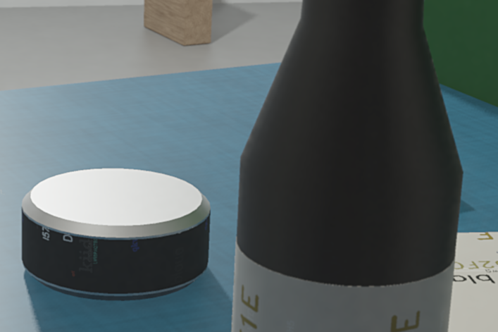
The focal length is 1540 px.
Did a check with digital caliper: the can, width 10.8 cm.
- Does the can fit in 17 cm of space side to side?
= Yes.
